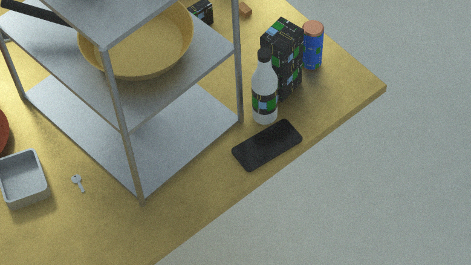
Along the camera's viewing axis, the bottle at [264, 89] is 1.86 m out.
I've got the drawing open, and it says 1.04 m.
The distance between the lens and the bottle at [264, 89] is 1.04 m.
